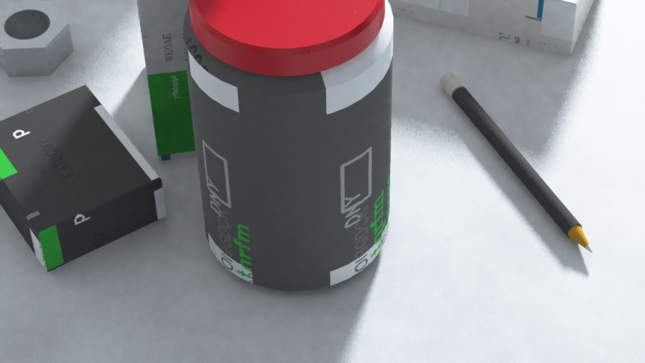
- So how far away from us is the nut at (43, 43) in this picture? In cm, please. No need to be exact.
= 81
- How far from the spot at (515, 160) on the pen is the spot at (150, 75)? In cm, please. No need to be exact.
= 18
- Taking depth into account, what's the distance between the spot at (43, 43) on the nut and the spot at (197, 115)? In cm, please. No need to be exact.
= 18
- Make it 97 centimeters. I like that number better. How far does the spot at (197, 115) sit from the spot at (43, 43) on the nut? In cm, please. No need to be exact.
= 18
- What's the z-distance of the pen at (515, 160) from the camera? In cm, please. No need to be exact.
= 76
